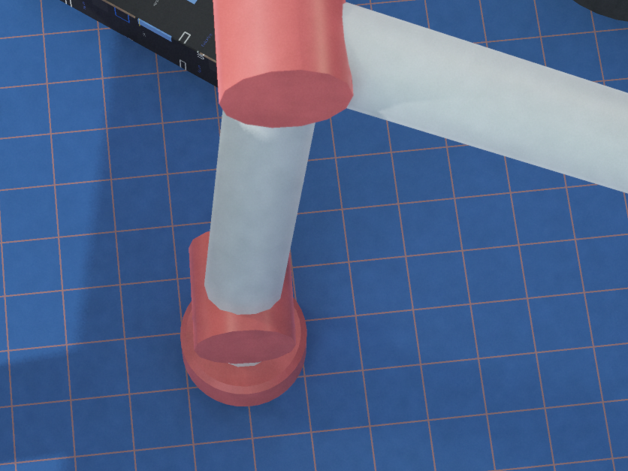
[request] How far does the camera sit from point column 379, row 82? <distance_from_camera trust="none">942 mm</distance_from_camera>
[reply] Roughly 1058 mm
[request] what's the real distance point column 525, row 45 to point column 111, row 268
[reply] Roughly 338 mm
